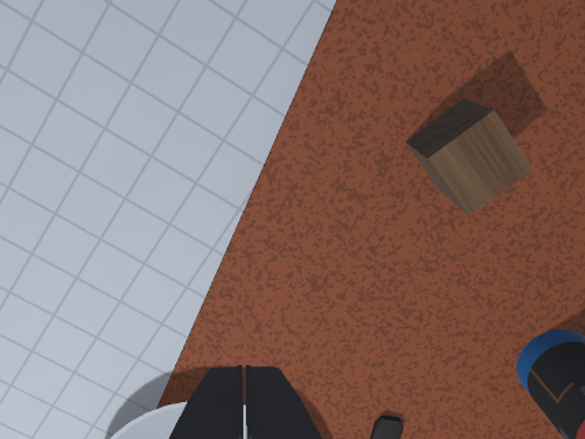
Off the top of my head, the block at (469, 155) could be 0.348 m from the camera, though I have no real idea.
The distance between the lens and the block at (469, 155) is 0.316 m.
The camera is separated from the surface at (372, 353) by 0.397 m.
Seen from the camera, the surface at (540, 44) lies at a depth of 0.341 m.
